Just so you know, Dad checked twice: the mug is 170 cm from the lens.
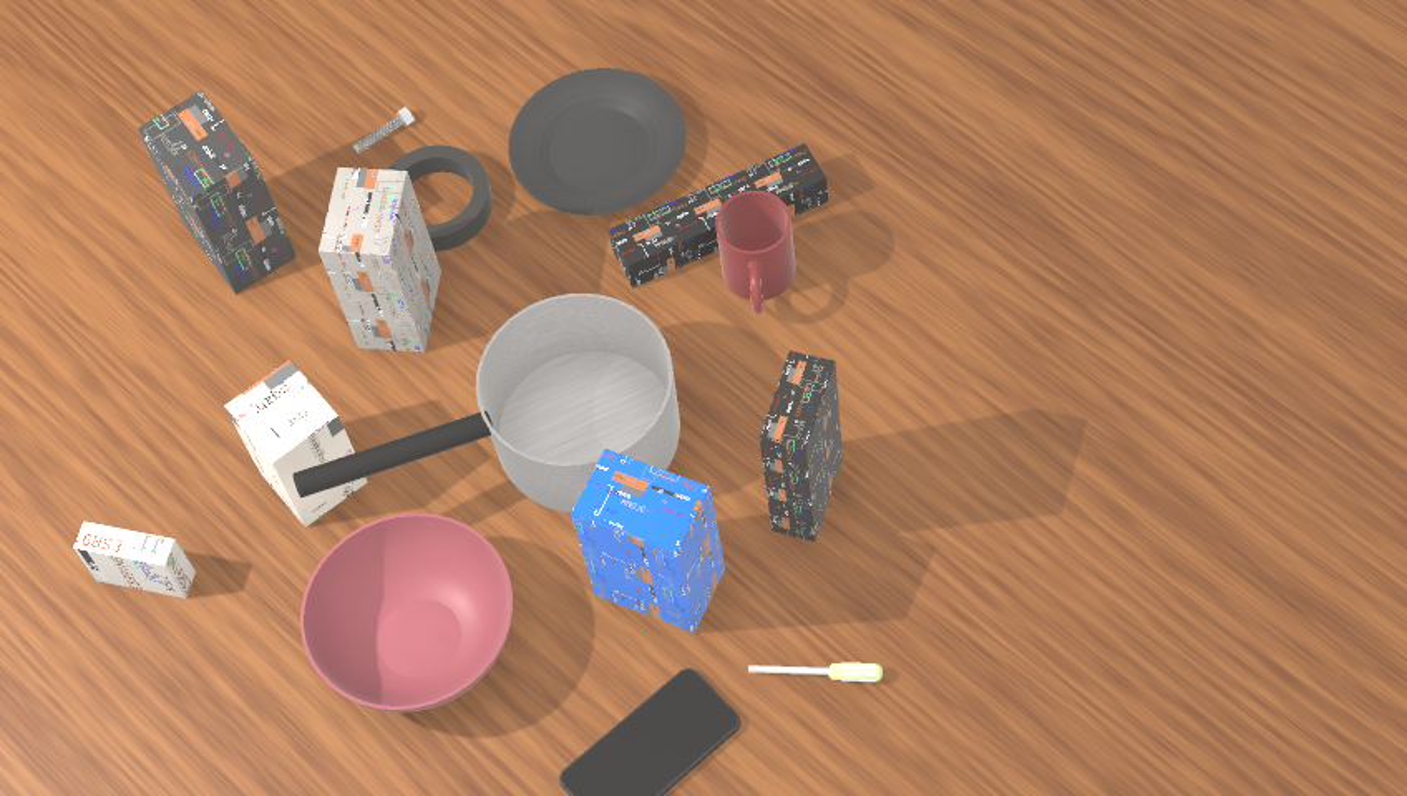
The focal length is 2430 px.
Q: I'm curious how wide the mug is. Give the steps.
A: Distance = 170.0 cm, as given
Edges: (720, 256), (794, 248)
Span in the image = √((794 − 720)² + (256 − 248)²) = 74 px
Physical span = distance × span in the image / focal length = 170.0 × 74 / 2430 = 5.2 cm
